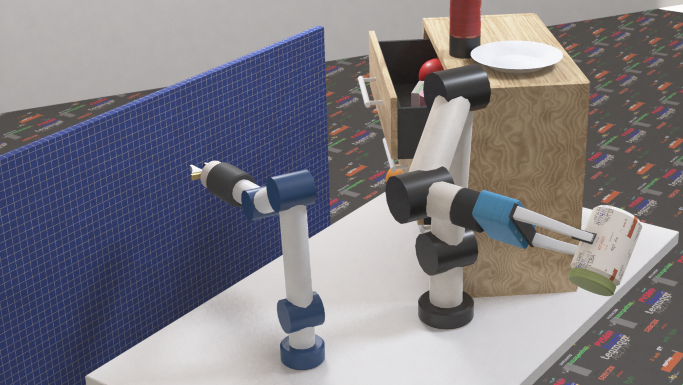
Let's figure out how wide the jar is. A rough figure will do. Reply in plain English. The jar: about 7 cm.
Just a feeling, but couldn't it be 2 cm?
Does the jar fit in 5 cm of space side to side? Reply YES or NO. NO
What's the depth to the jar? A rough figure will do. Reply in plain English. Maybe 176 cm.
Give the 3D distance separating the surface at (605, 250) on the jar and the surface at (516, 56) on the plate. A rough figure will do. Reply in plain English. 65 cm or so.
